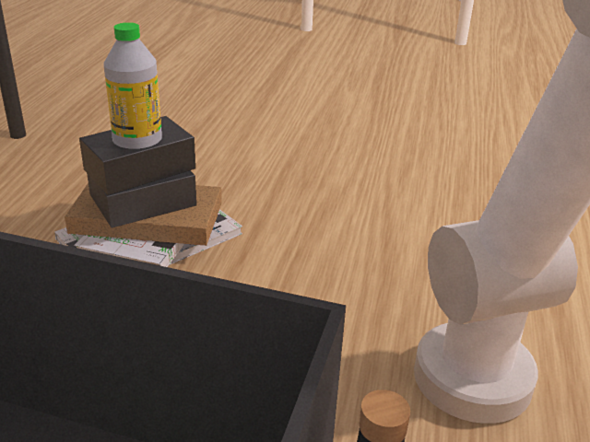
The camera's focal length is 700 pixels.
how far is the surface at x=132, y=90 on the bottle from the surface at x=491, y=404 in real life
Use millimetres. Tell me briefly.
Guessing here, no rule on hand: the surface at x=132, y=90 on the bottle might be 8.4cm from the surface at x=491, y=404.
Roughly 534 mm.
